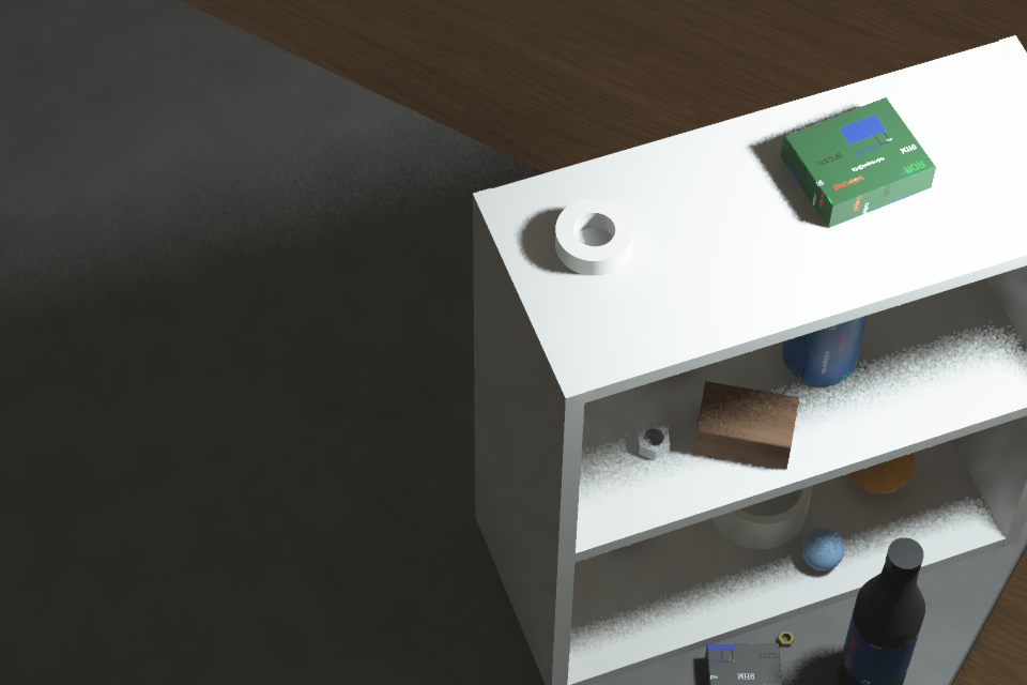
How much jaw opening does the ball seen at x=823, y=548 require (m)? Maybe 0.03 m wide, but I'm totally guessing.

0.04

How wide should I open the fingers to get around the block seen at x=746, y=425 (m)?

0.08

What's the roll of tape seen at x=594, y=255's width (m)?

0.06

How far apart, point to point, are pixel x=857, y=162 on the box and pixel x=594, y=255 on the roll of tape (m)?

0.22

